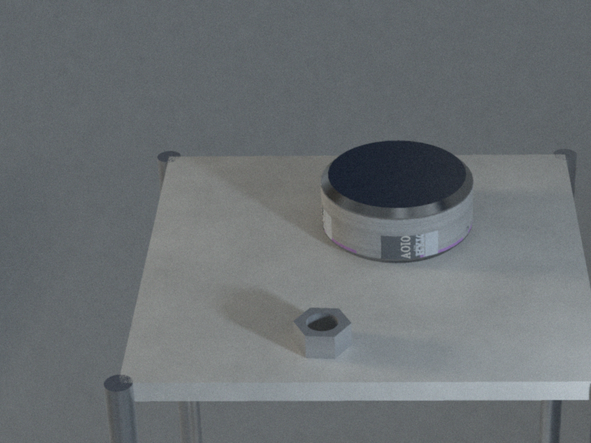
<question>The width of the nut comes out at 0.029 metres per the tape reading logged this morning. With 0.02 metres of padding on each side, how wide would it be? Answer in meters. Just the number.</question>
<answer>0.069</answer>
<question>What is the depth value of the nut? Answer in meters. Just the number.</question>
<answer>0.859</answer>
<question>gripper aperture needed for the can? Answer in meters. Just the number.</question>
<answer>0.083</answer>
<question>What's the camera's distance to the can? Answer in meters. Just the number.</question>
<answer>0.928</answer>
